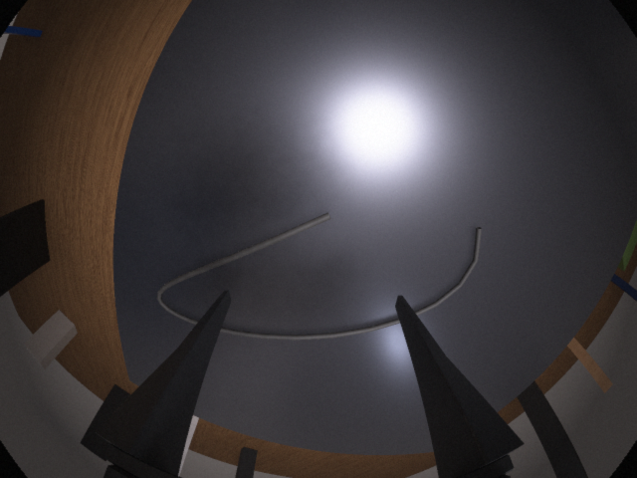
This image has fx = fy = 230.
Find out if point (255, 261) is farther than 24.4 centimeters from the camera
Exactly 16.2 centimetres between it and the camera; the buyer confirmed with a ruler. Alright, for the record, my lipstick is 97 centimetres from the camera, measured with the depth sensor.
no
